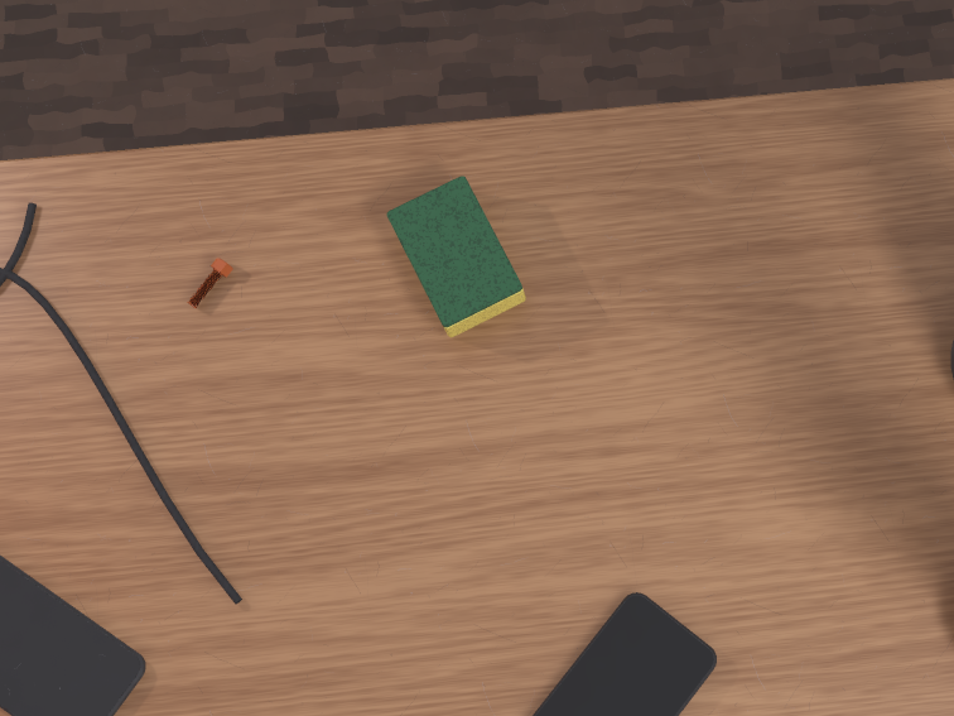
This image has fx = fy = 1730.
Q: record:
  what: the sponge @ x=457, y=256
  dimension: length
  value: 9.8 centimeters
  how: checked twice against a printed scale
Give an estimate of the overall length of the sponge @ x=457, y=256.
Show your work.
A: Physical size = 9.8 cm (as stated)
No estimate is needed, so the answer is 9.8 cm.
